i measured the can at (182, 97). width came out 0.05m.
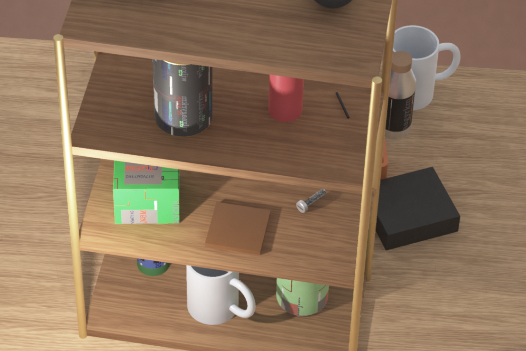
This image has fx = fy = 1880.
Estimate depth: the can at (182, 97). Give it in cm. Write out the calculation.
Real size ~ 5.0 cm (your figure)
Endpoints: (153, 98), (212, 98)
Size in the image = 212 - 153 = 59 px
Depth = focal length * real size / size in the image = 1880 * 5.0 / 59 = 159.3 cm
